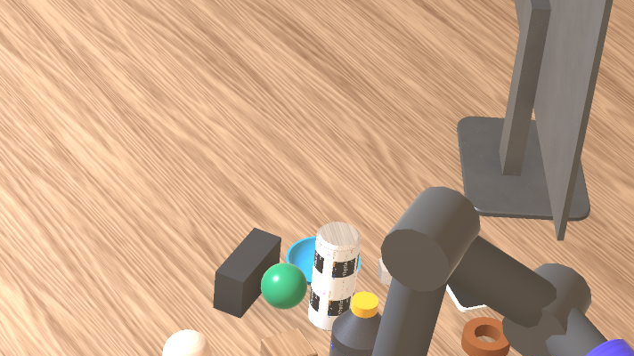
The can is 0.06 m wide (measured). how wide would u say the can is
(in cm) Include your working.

Physical size = 6.0 cm (as stated)
There's nothing to calculate: the width is 6.0 cm.
